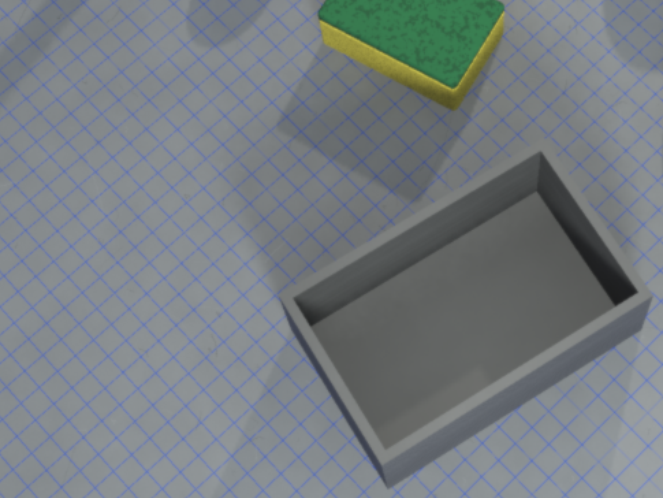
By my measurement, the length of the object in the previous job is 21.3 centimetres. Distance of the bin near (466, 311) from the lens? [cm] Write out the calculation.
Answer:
Real size ≈ 16.6 cm
Edges: (330, 393), (604, 227)
Size in the image = √((604 − 330)² + (393 − 227)²) = 320 px
Focal length ≈ 1710 px
Depth = focal length × real size ÷ size in the image = 1710 × 16.6 ÷ 320 = 88.7 cm
